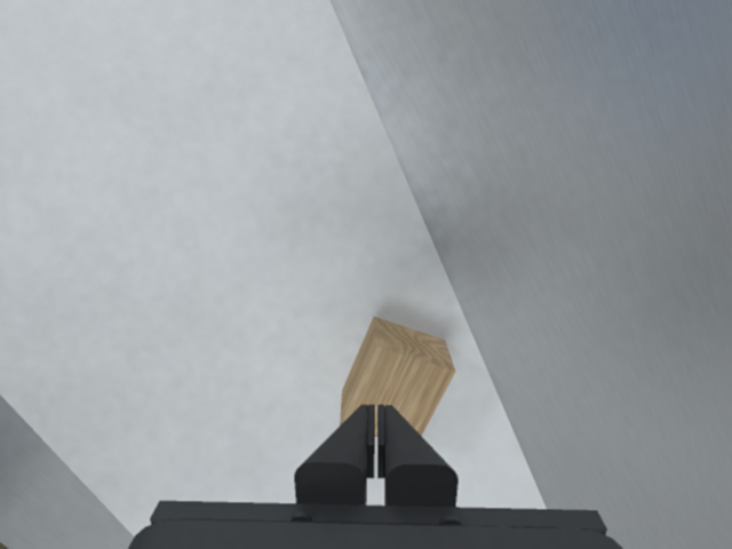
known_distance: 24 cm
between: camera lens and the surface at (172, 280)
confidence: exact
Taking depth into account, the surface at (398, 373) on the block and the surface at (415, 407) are 2 cm apart.
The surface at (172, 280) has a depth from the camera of 24 cm.
